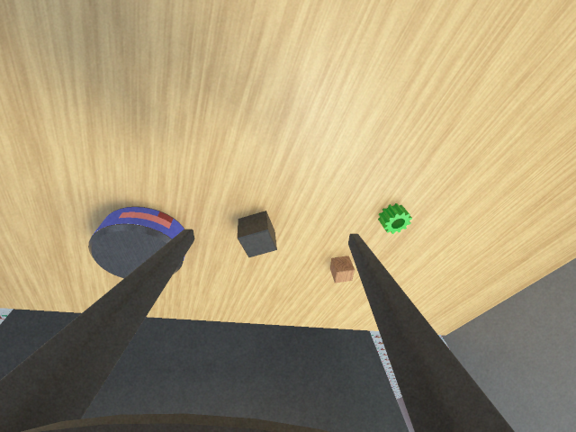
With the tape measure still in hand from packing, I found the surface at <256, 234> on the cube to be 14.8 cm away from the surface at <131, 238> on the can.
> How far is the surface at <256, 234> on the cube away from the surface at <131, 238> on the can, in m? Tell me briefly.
It's 0.148 meters, as stated.
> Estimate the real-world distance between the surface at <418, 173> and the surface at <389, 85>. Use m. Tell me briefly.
I get 0.133 meters.
